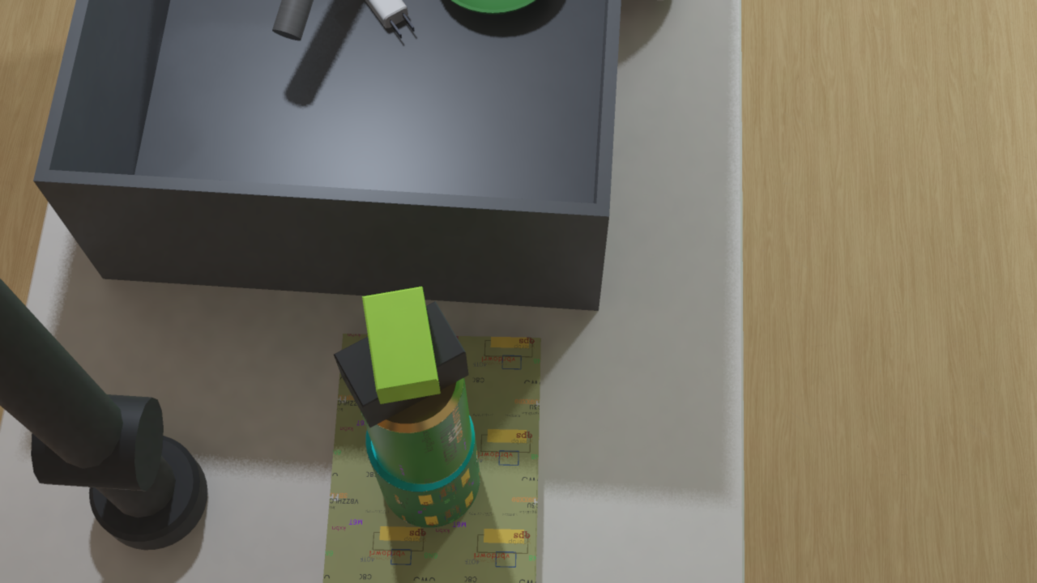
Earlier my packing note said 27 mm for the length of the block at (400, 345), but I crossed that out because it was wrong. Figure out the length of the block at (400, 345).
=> about 61 mm
